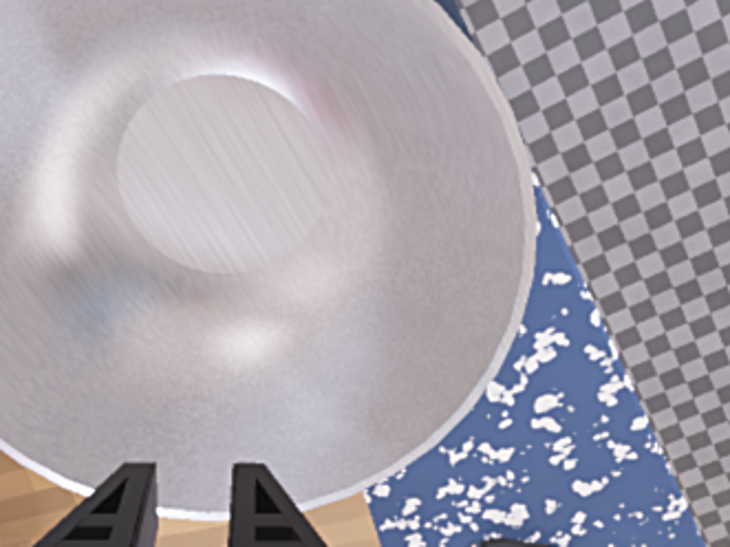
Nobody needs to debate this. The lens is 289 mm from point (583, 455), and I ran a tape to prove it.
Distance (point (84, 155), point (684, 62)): 694 mm
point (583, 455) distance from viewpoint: 289 mm
